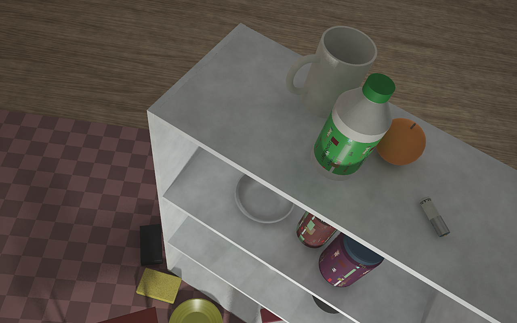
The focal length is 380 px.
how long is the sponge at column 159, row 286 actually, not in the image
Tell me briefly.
The longest visible dimension of the sponge at column 159, row 286 is 4.3 in.
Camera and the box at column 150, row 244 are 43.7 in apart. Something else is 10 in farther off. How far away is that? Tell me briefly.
That comes to 53.7 in.
